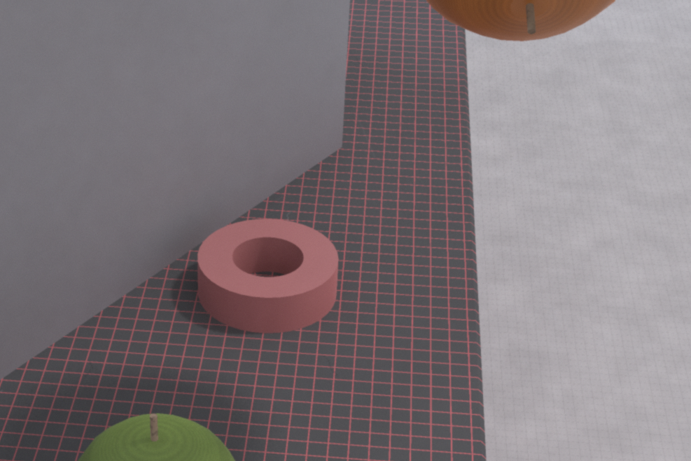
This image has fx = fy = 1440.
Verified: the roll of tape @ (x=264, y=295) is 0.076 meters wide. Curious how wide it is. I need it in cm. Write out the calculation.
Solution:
True size = 7.6 cm (as stated)
There's nothing to calculate: the width is 7.6 cm.
